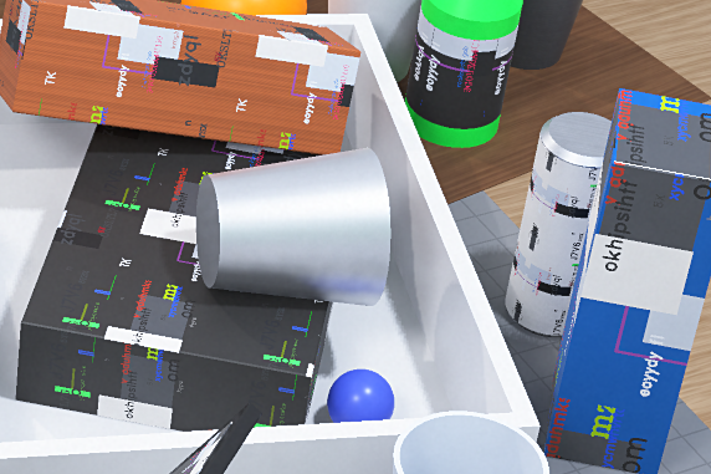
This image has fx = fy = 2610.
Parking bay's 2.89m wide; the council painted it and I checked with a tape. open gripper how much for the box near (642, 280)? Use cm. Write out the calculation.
Distance from the camera ≈ 140.1 cm
Edges: (579, 268), (703, 297)
Size in the image = √((703 - 579)² + (297 - 268)²) = 127 px
True size = distance from the camera × size in the image / focal length = 140.1 × 127 / 2610 = 6.8 cm
